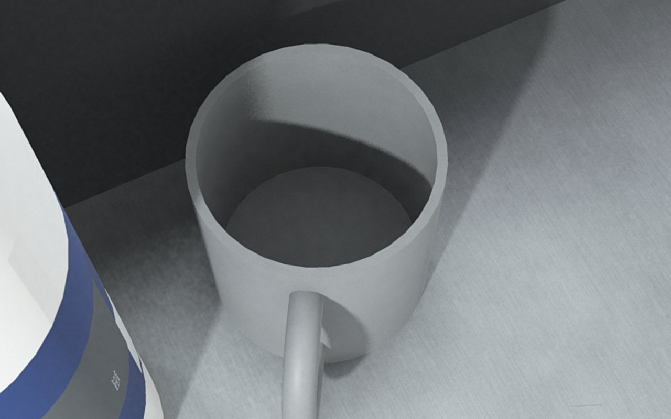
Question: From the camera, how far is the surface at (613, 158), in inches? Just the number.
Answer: 16.7

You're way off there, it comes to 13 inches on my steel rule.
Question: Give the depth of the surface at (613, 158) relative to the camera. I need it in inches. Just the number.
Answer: 13

